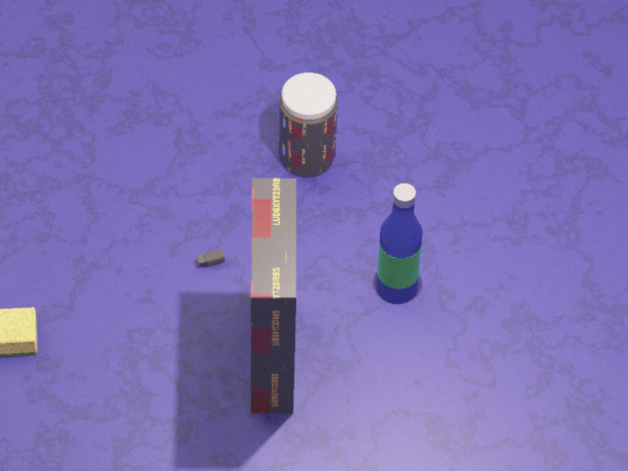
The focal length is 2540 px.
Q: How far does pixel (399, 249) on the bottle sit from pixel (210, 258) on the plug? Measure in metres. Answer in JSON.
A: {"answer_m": 0.3}
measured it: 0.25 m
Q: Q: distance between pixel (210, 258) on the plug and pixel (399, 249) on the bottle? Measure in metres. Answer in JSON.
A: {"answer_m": 0.25}
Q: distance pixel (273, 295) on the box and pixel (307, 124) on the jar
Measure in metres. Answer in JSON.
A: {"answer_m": 0.37}
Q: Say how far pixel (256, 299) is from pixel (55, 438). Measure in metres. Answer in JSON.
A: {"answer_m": 0.33}
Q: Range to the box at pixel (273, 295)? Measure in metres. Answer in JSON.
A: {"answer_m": 2.76}
